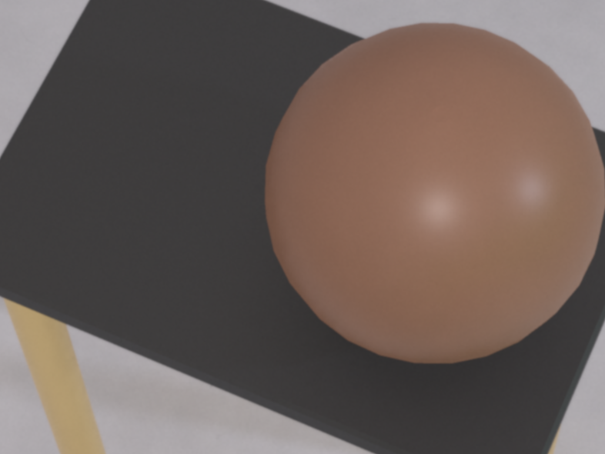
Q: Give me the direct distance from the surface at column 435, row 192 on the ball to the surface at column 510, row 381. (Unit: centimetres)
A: Around 6.7 centimeters.
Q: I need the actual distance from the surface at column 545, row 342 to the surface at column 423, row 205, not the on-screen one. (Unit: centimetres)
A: Around 6.8 centimeters.
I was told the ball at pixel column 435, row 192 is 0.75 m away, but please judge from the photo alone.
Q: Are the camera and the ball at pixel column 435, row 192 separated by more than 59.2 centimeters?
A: No.
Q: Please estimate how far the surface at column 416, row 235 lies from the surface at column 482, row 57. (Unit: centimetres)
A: Around 3.7 centimeters.
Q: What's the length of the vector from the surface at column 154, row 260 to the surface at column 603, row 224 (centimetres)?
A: Around 9.5 centimeters.
